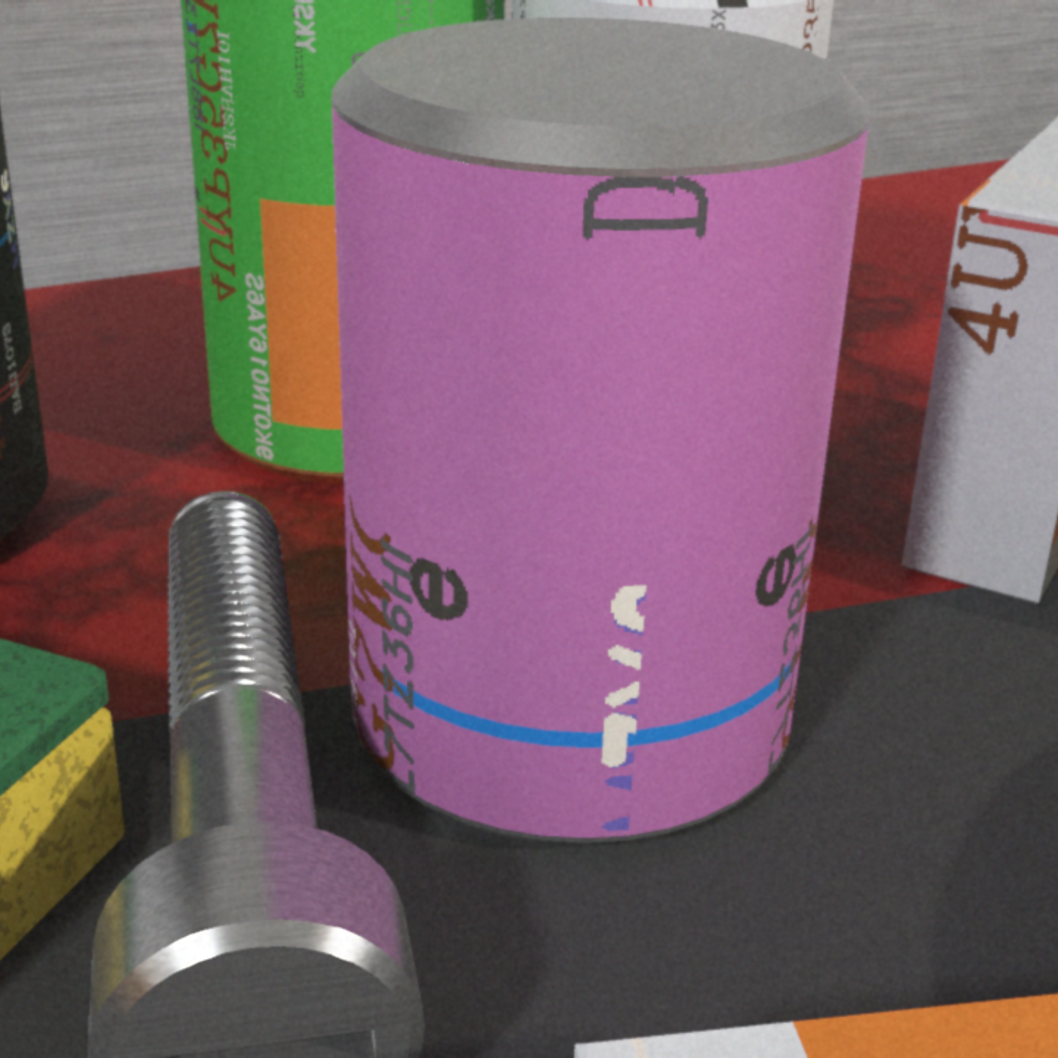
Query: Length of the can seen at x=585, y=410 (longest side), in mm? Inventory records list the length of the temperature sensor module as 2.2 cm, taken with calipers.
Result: 125mm.
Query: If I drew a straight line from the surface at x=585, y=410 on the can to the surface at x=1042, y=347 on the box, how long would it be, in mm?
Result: 121mm.
